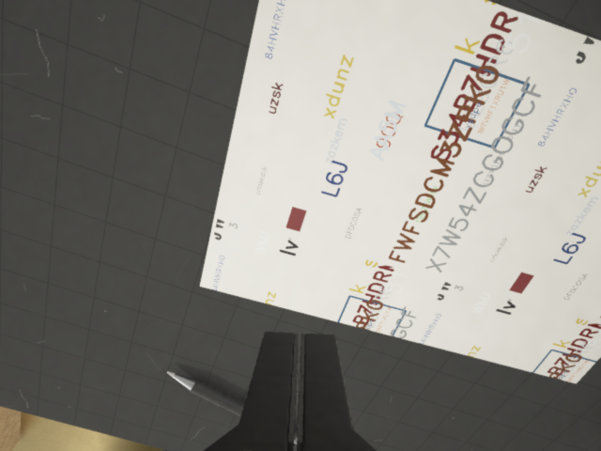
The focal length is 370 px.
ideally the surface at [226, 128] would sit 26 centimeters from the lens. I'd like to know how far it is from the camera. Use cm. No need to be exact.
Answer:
21
